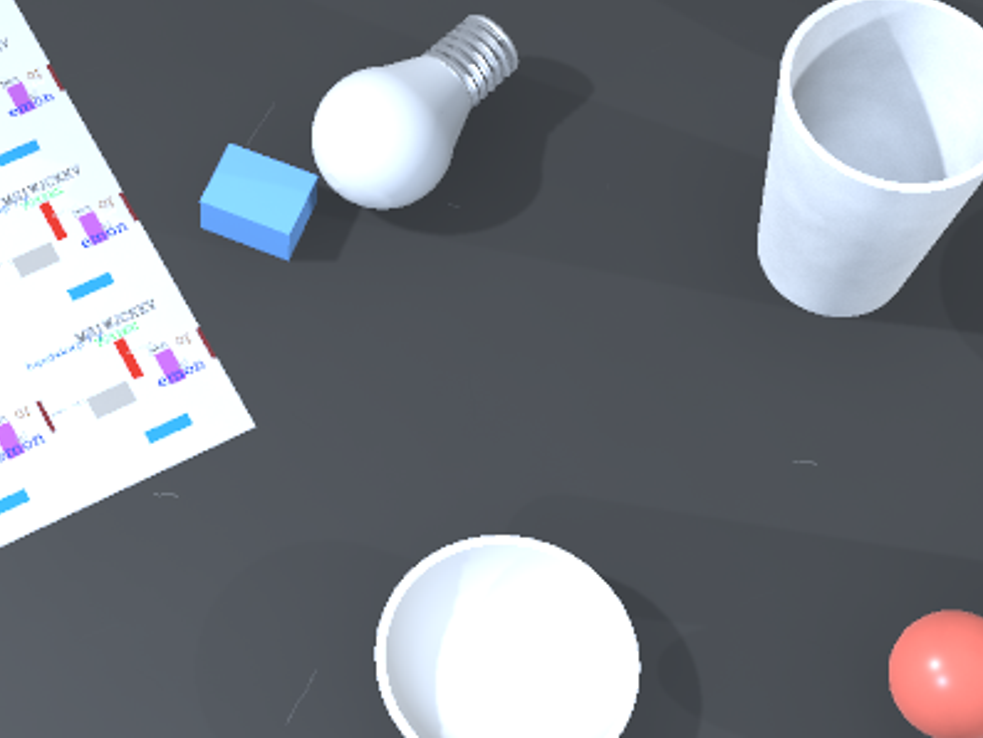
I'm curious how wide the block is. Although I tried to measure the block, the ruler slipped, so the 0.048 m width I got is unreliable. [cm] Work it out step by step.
Distance from the camera ≈ 88.7 cm
Edges: (210, 183), (305, 219)
Apparent size = sqrt((305 - 210)^2 + (219 - 183)^2) = 102 px
Focal length ≈ 2600 px
Actual size = distance from the camera * apparent size / focal length = 88.7 * 102 / 2600 = 3.5 cm
